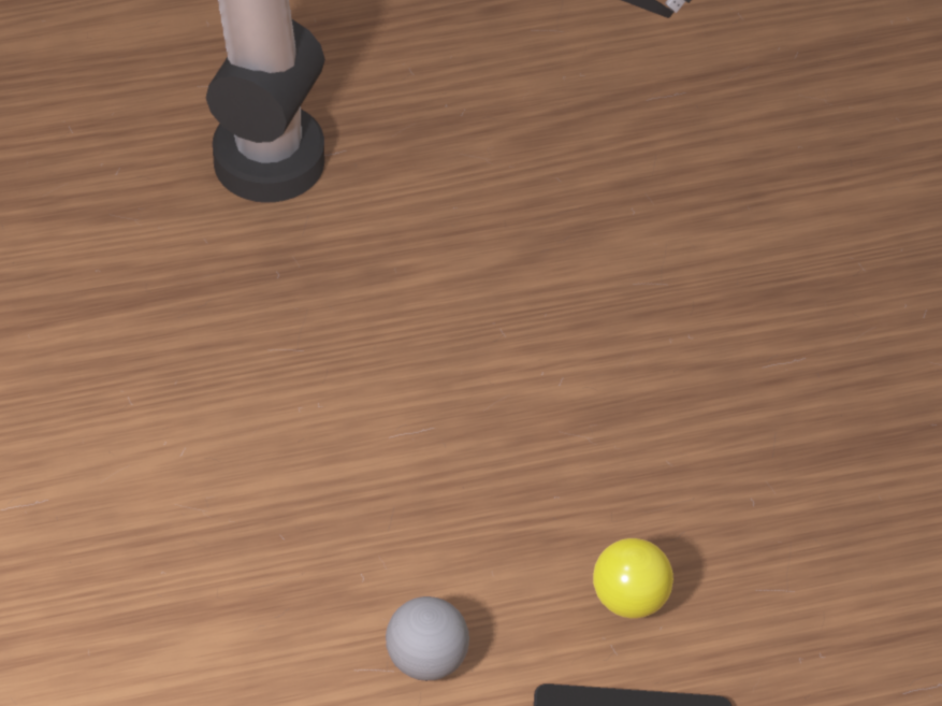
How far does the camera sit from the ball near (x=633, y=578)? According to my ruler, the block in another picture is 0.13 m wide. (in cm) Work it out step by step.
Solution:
Actual size ≈ 6.3 cm
Opposite edges: (593, 578), (672, 578)
Size in the image = 672 - 593 = 79 px
Focal length ≈ 2500 px
Distance = focal length × actual size / size in the image = 2500 × 6.3 / 79 = 199.4 cm
